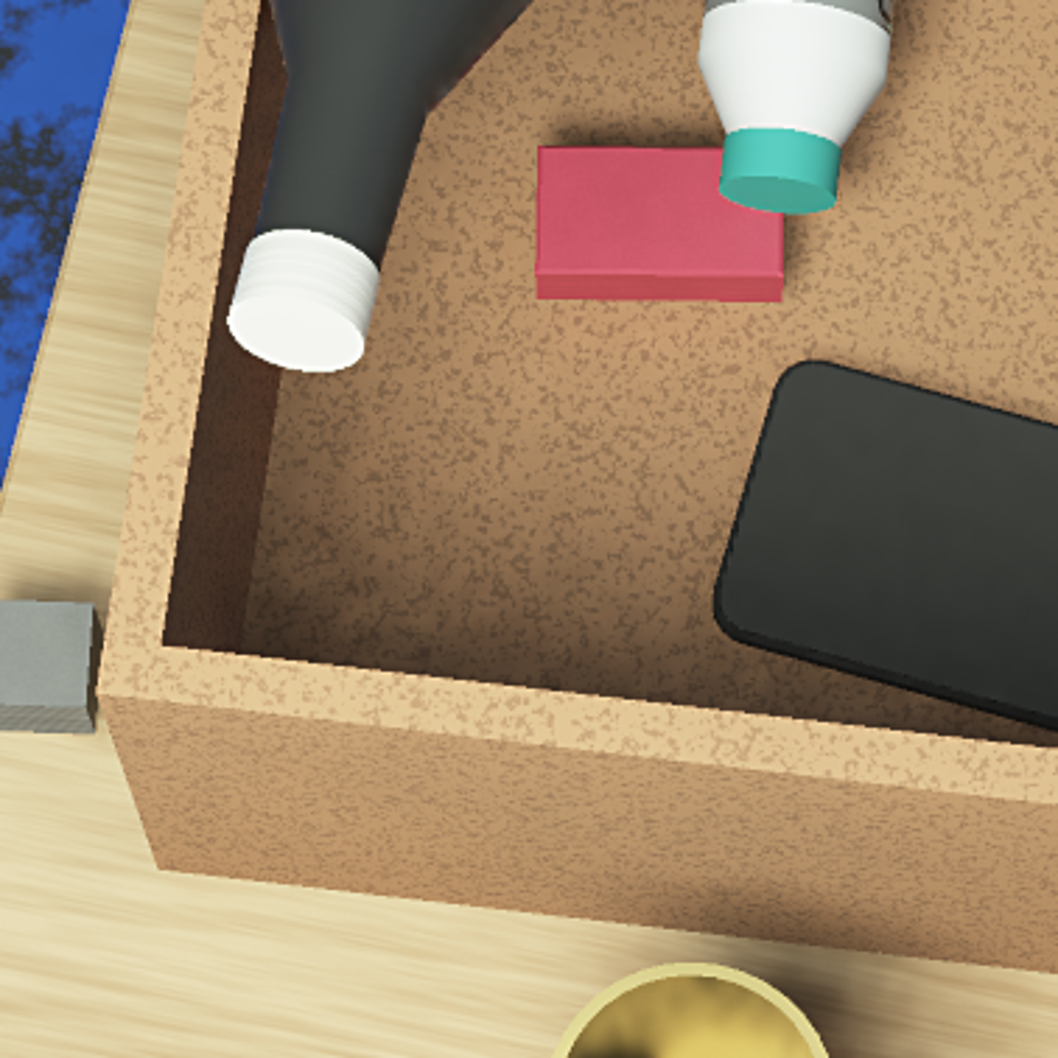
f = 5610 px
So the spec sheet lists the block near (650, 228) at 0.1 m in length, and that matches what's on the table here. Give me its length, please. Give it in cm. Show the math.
Real size ≈ 10.0 cm (your figure)
So the length is 10.0 cm.
